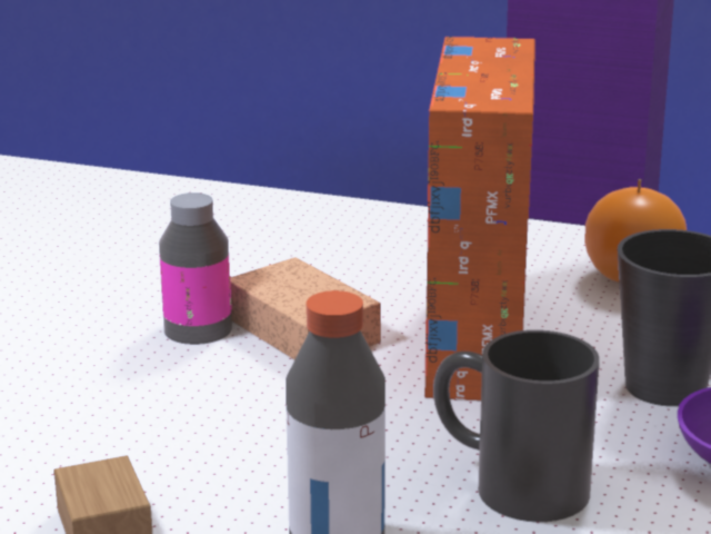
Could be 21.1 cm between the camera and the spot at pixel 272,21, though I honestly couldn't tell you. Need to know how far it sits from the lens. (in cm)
Roughly 427.8 cm.
